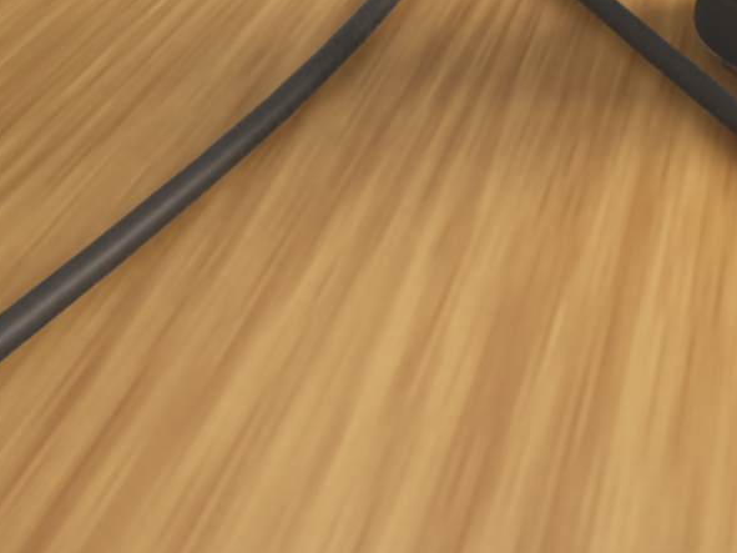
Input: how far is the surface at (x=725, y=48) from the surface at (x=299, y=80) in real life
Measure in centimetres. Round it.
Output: 10cm
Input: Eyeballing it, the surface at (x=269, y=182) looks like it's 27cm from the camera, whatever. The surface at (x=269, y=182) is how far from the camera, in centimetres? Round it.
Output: 26cm
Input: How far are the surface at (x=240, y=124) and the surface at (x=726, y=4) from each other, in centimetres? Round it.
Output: 11cm
